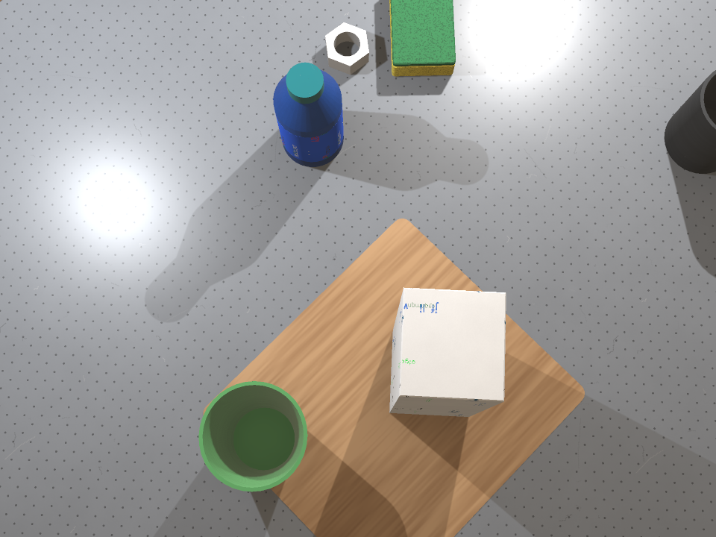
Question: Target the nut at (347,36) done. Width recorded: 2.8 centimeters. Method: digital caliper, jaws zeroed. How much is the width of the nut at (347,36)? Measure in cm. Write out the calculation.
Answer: True size ≈ 2.8 cm (from the question)
Answer: 2.8 cm
